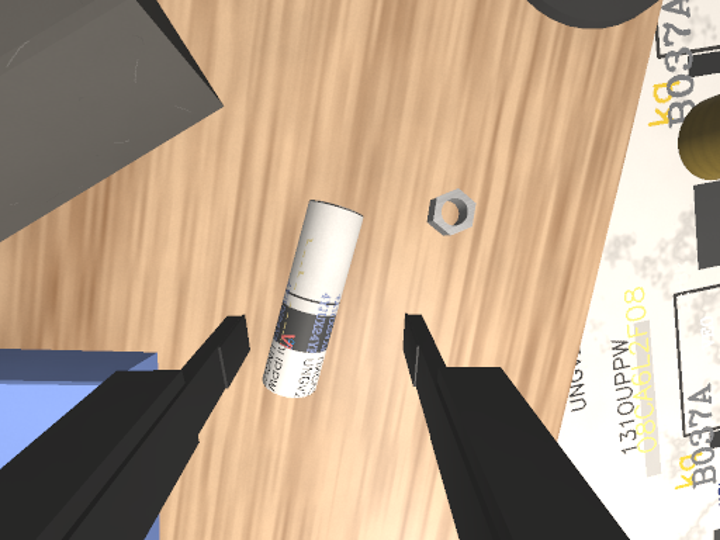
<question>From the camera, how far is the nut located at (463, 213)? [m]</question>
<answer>0.116</answer>
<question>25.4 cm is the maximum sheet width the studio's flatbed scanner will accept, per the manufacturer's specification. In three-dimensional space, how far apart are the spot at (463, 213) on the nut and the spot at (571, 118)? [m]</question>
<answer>0.063</answer>
